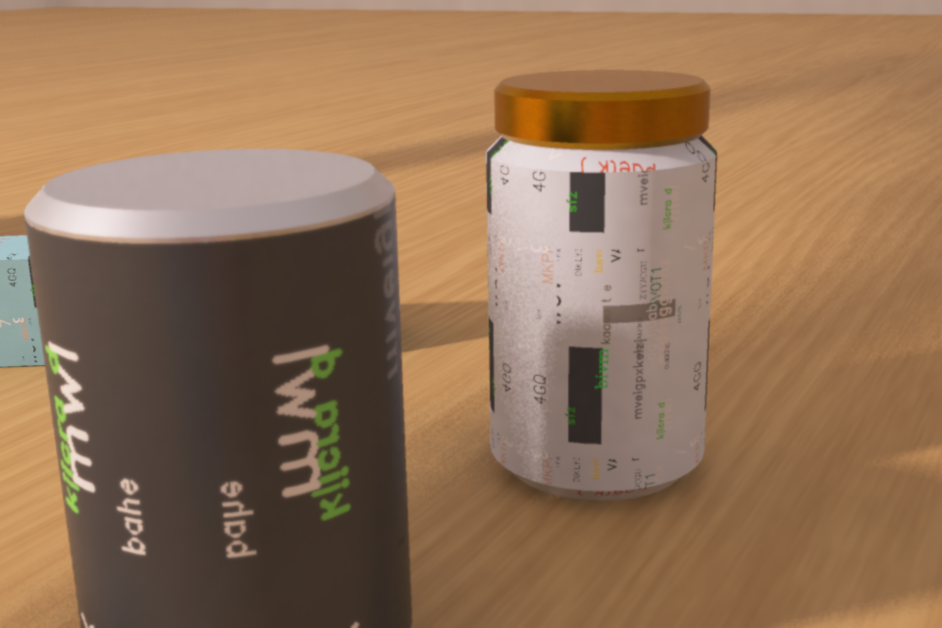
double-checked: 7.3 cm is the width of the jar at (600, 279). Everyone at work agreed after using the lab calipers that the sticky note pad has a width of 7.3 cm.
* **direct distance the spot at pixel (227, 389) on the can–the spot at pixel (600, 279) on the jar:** 14.8 cm
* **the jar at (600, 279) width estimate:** 7.3 cm
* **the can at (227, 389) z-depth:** 24.8 cm
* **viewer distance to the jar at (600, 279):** 36.2 cm
